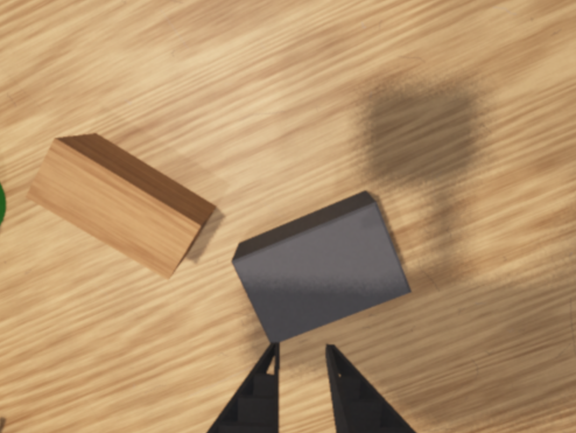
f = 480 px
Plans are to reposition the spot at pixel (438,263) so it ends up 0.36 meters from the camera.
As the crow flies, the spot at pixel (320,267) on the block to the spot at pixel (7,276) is 0.207 meters.
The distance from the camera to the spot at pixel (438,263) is 0.302 meters.
